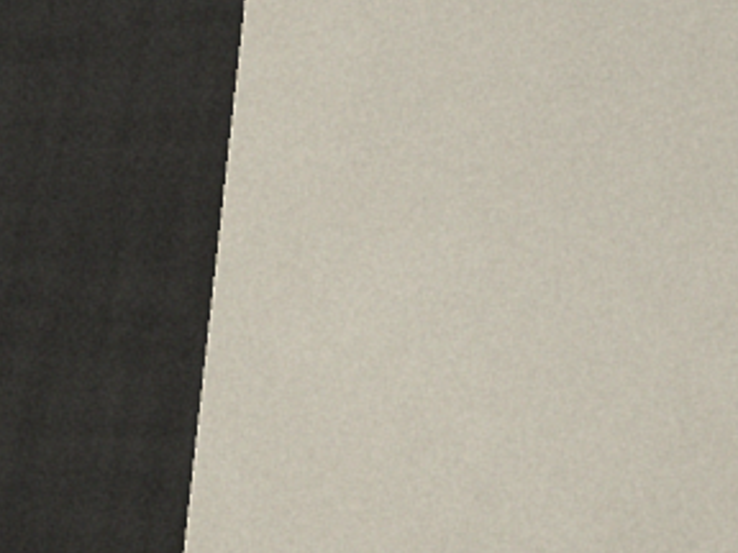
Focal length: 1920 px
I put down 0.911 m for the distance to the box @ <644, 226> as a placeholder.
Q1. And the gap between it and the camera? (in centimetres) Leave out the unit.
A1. 18.8

